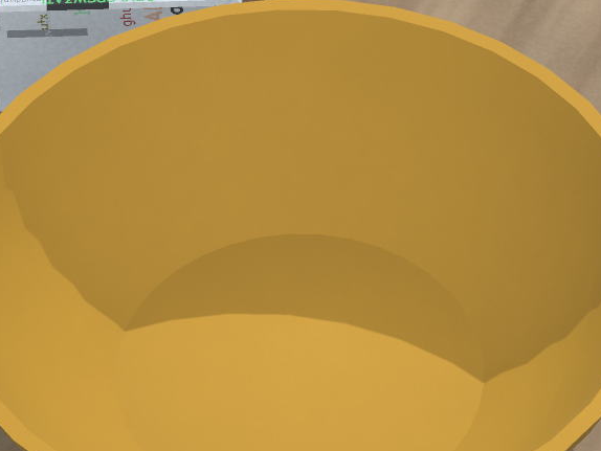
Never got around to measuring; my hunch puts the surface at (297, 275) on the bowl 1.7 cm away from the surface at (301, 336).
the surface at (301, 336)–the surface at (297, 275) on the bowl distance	1.5 cm.
